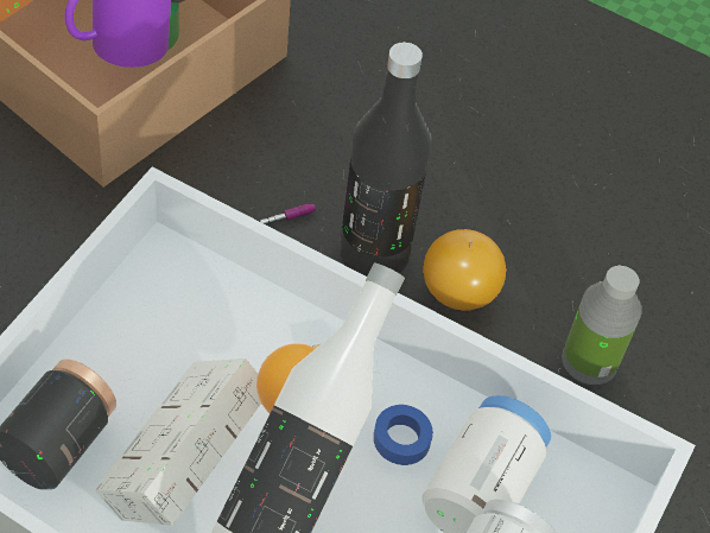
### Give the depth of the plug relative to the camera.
about 1485 mm

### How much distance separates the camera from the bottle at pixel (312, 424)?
about 1135 mm

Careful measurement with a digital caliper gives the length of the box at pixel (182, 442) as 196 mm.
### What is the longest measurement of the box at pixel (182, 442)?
196 mm

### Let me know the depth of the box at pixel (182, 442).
about 1287 mm

